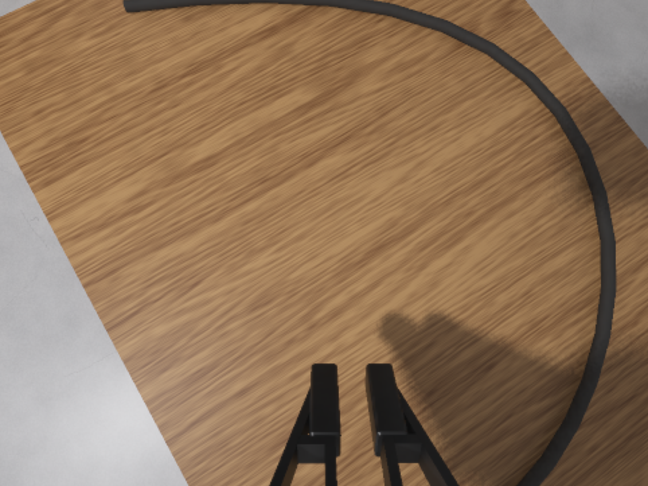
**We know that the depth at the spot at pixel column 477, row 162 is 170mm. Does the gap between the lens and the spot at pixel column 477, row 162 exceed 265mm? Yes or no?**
no

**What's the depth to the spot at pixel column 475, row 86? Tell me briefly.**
178mm from the camera.

